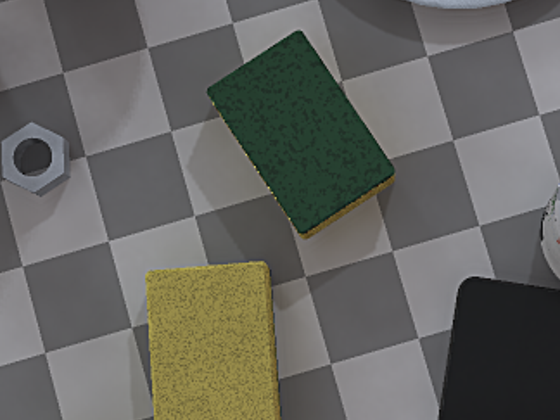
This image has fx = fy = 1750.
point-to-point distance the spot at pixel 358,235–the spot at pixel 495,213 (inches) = 3.4
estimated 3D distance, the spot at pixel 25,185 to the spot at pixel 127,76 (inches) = 3.8
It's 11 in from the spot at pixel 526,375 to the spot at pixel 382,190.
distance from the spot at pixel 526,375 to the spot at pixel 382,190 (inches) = 11
